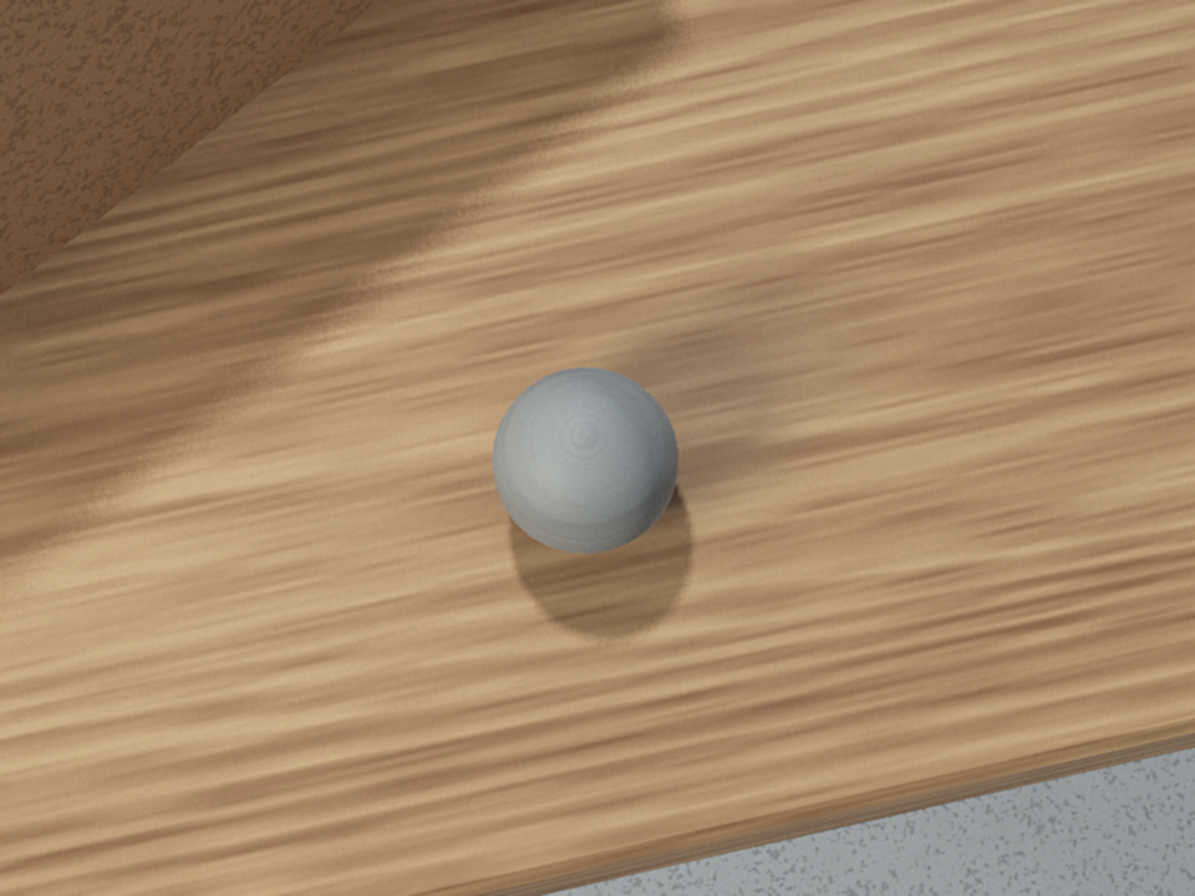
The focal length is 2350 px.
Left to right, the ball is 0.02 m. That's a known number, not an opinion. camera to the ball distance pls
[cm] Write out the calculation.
Physical size = 2.0 cm (as stated)
Opposite edges: (492, 460), (677, 460)
Size in the image = 677 − 492 = 185 px
Distance from the camera = focal length × physical size ÷ size in the image = 2350 × 2.0 ÷ 185 = 25.4 cm
